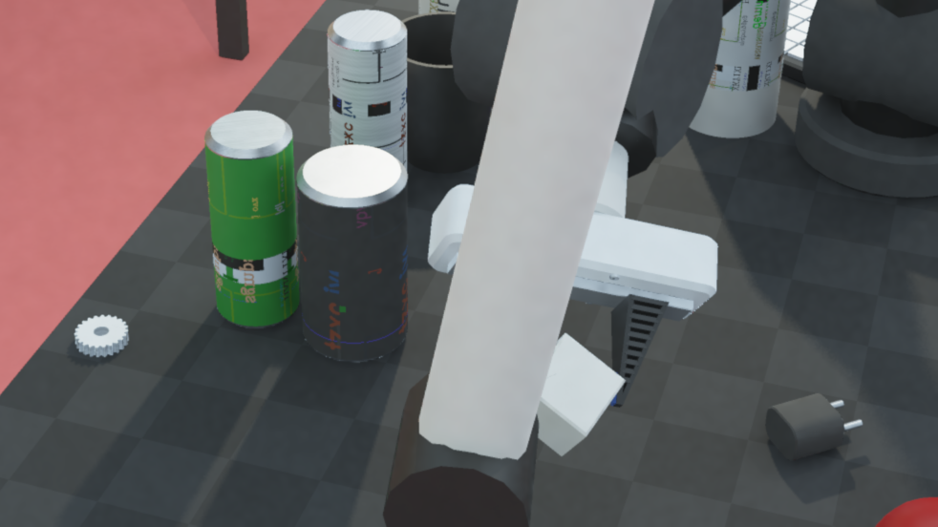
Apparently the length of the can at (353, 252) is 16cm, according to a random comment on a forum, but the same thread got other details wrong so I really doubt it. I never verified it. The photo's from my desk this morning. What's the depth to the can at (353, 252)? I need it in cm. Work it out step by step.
Physical size ~ 13.3 cm
Edge pixels: (351, 145), (351, 361)
Size in the image = 361 - 145 = 216 px
Focal length ~ 1780 px
Depth = focal length * physical size / size in the image = 1780 * 13.3 / 216 = 109.6 cm
